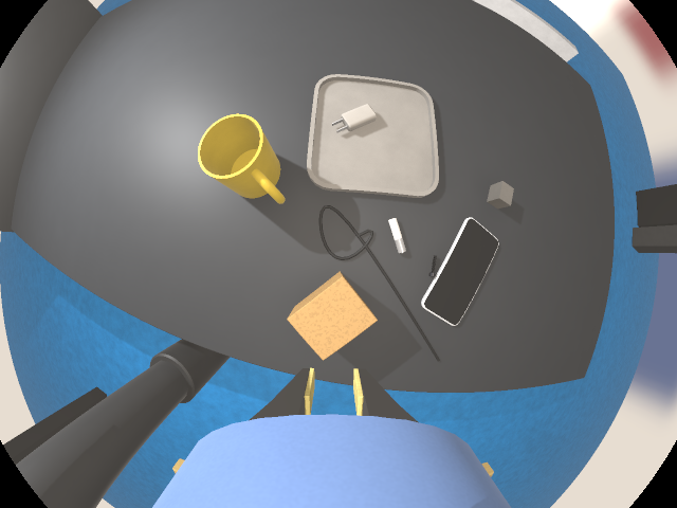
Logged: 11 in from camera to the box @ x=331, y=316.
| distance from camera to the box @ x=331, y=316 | 11 in |
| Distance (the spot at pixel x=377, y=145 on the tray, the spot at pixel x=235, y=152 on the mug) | 9 in |
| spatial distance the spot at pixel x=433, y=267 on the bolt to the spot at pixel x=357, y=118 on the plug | 10 in |
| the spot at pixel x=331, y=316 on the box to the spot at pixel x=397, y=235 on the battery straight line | 6 in |
